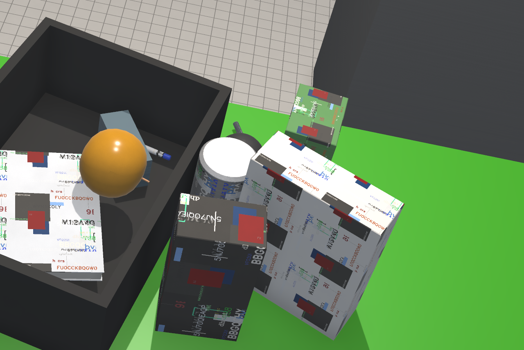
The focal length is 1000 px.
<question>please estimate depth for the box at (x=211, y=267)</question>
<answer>1049 mm.</answer>
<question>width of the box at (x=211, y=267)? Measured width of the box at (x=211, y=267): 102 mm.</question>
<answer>102 mm.</answer>
